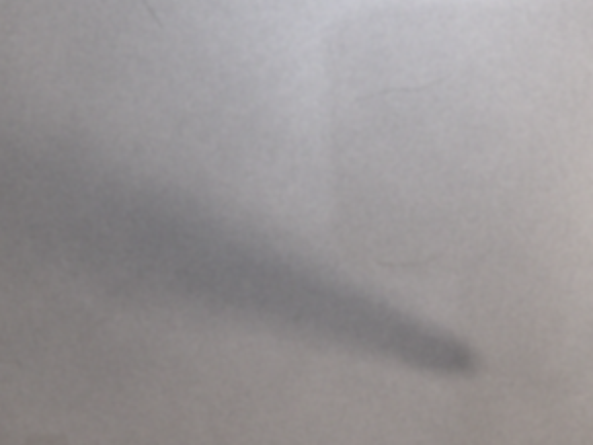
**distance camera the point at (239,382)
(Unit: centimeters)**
11.3

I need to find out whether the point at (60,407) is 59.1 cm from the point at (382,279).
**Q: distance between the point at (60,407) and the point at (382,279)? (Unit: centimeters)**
5.4

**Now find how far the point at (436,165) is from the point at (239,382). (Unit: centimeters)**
4.5

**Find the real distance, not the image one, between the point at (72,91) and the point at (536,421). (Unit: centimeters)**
8.4

